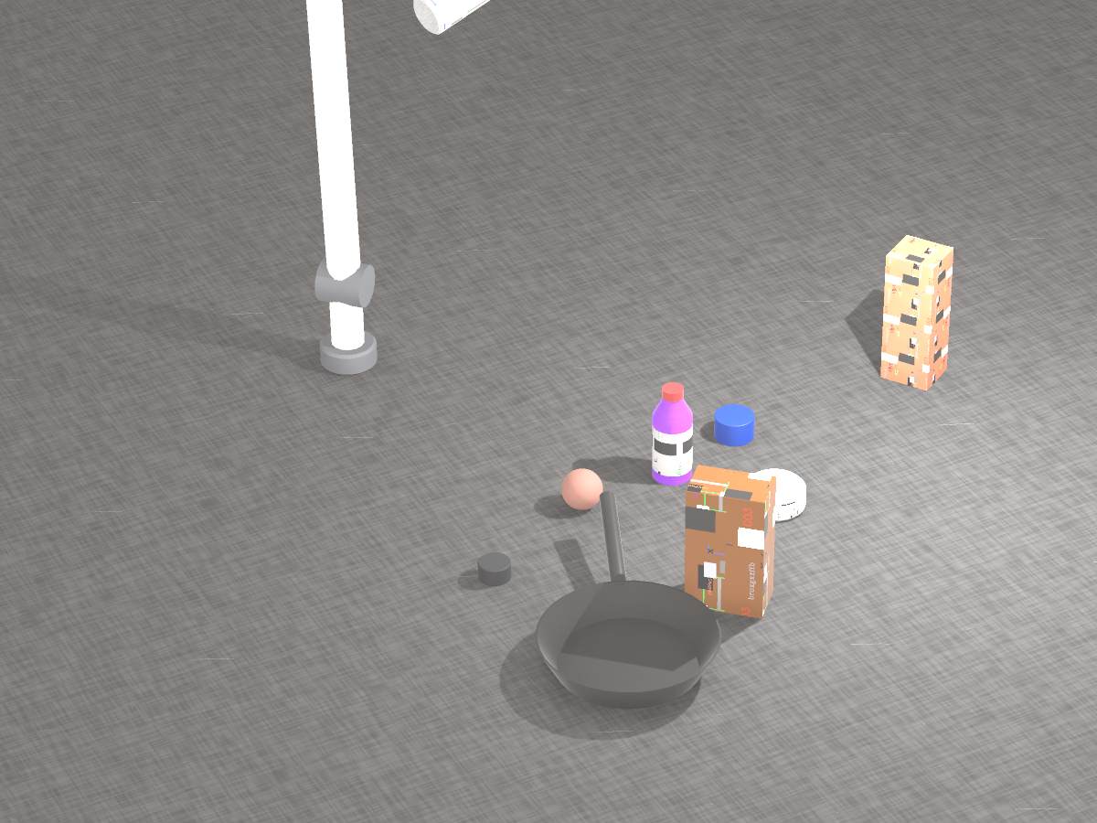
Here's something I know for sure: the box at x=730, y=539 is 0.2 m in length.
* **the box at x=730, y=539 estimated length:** 0.2 m.
